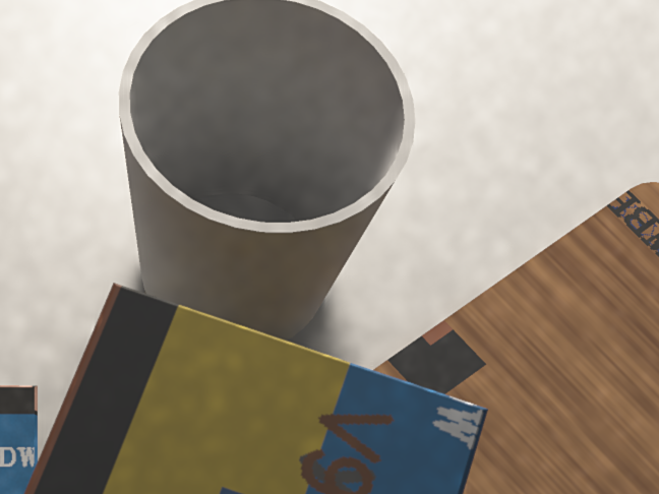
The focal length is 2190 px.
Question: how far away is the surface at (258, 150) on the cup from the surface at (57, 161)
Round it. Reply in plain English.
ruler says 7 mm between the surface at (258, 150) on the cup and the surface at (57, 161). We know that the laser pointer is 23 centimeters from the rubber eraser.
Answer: About 7 centimeters, going by the photo. Is 7 mm a typo?

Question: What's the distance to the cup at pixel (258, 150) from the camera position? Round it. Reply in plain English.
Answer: 66 centimeters or so.

